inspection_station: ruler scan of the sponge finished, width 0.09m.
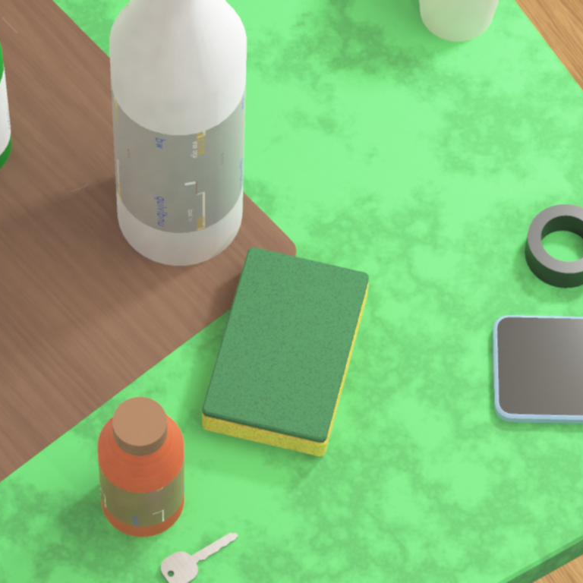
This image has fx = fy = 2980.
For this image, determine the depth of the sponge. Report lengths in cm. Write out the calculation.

Physical span ≈ 9.0 cm (given)
Opposite edges: (223, 334), (348, 367)
Span in the image = √((348 - 223)² + (367 - 334)²) = 129 px
Depth = focal length · physical span / span in the image = 2980 · 9.0 / 129 = 207.9 cm
